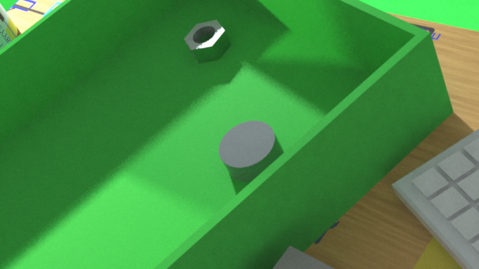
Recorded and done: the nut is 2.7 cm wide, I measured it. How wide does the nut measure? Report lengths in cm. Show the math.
True size = 2.7 cm (your figure)
There's nothing to calculate: the width is 2.7 cm.
